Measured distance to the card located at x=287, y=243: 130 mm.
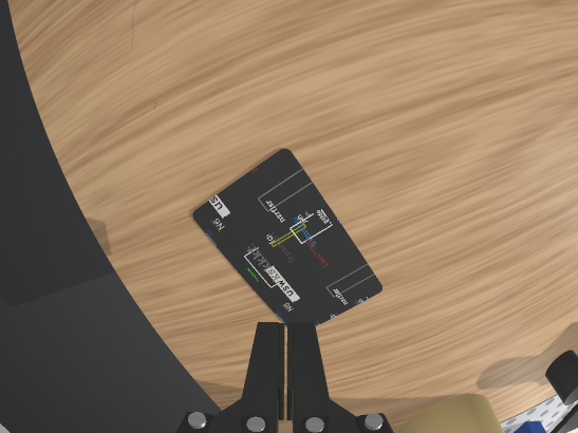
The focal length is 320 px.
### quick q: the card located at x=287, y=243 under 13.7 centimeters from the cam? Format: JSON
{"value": true}

